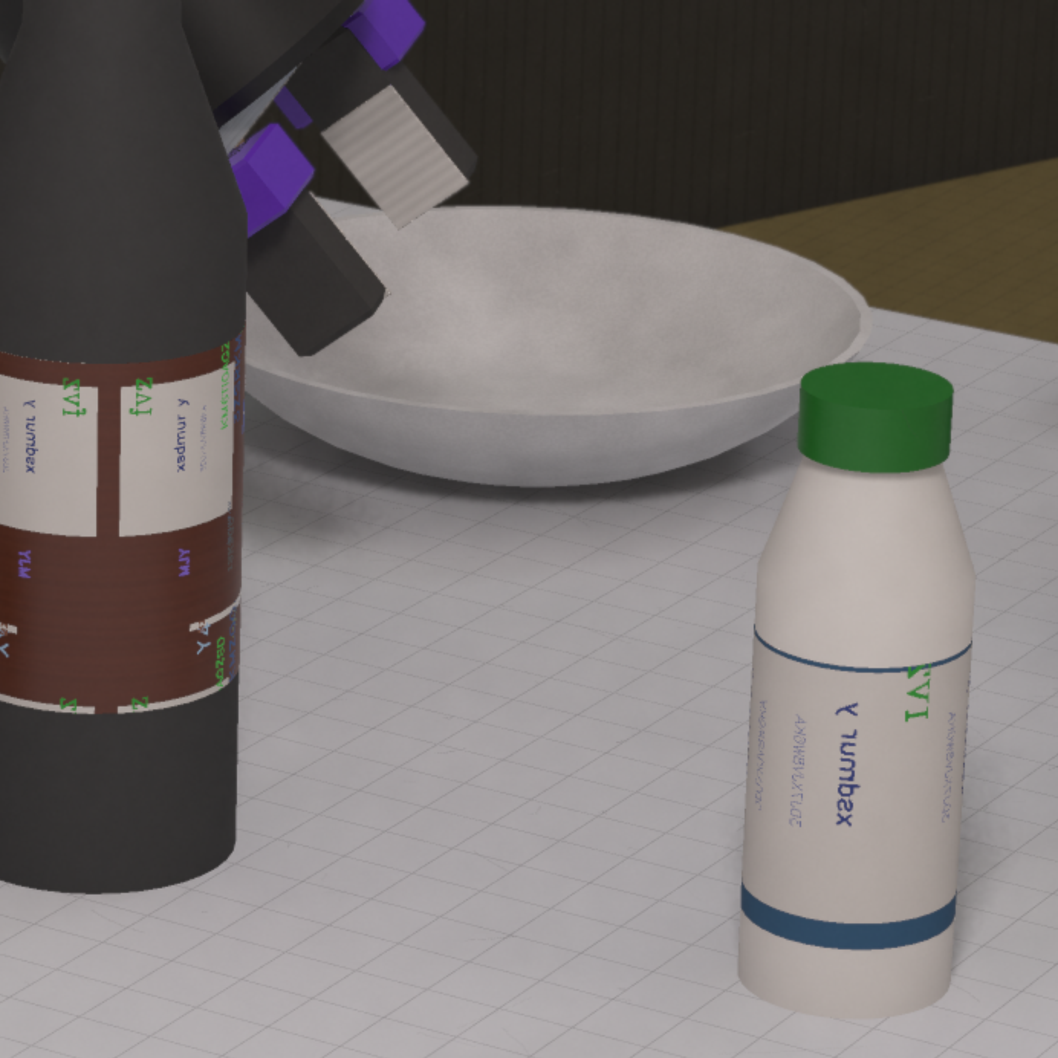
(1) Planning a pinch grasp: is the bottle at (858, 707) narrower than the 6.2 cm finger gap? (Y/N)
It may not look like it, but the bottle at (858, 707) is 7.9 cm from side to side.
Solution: N.
